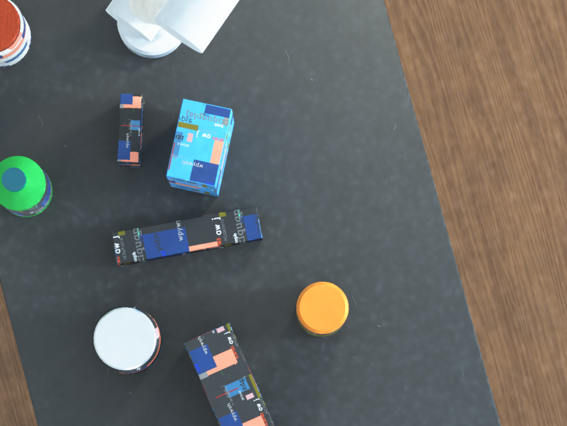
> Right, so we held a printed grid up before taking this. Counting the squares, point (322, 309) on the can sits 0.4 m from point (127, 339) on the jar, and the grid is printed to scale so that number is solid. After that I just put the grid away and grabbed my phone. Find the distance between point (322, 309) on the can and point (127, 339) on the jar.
0.4 m
